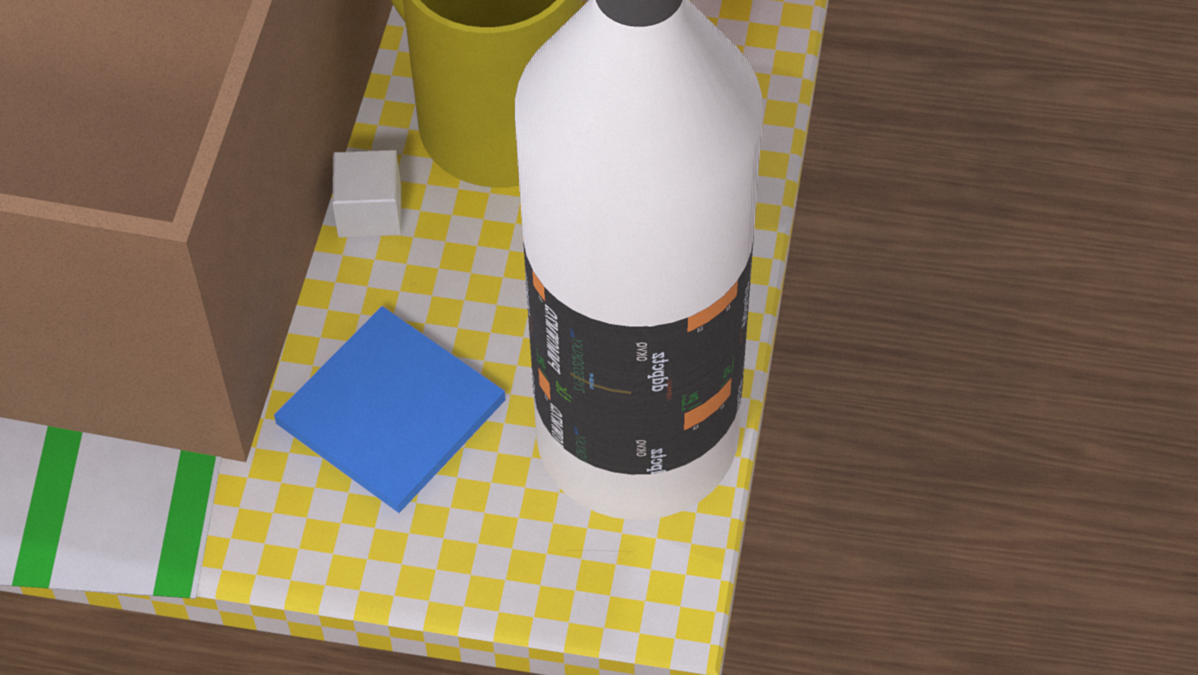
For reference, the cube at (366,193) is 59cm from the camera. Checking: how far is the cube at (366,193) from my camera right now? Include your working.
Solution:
Distance = 59.0 cm, as given
Answer: 59.0 cm
